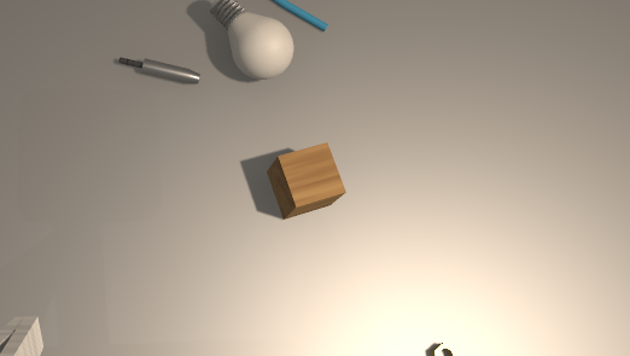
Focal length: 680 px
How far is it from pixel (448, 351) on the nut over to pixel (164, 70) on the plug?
230 millimetres.
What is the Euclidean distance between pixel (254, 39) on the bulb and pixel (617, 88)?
267 millimetres.
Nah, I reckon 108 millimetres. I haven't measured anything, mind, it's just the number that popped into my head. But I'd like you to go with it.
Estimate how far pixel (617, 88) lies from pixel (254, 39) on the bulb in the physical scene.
267 millimetres.
